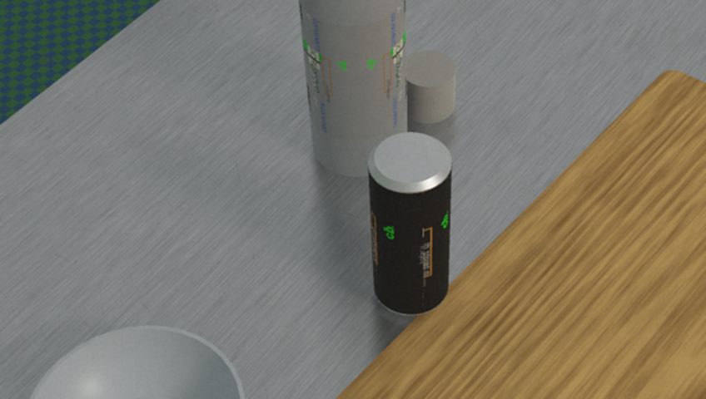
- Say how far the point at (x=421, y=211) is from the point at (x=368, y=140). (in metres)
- Approx. 0.162 m.
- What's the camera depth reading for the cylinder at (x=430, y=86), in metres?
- Approx. 0.939 m.
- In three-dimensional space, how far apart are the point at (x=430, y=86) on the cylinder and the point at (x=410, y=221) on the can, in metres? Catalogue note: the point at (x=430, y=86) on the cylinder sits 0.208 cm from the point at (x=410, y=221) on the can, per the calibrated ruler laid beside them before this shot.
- About 0.208 m, going by the photo. Is 0.208 cm a typo?
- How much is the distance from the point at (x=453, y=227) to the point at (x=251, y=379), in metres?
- Approx. 0.195 m.
